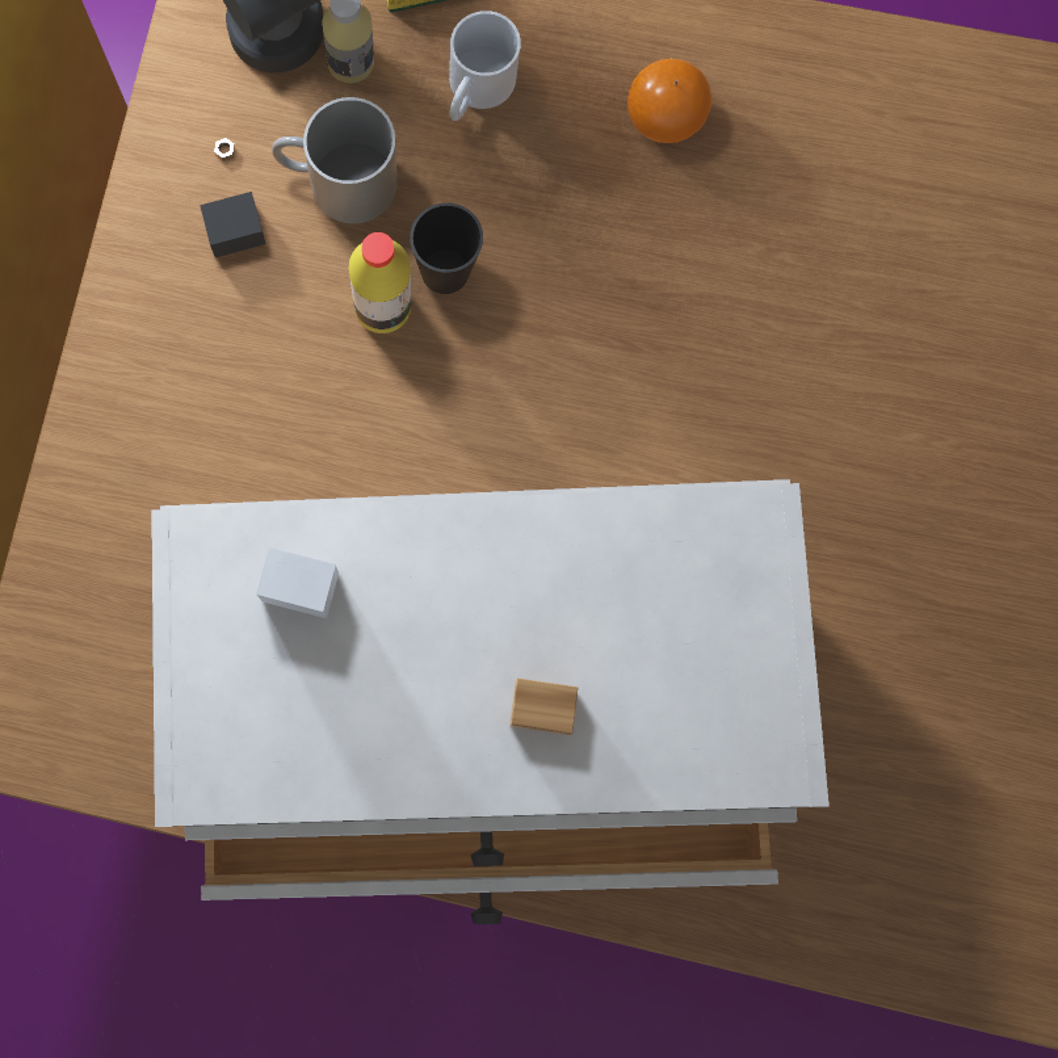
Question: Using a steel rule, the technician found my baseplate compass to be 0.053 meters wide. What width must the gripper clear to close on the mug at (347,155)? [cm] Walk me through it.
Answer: Distance ≈ 162.2 cm
Endpoints: (312, 192), (390, 121)
Size in the image = √((390 − 312)² + (192 − 121)²) = 105 px
Focal length ≈ 1620 px
Physical size = distance × size in the image ÷ focal length = 162.2 × 105 ÷ 1620 = 10.5 cm
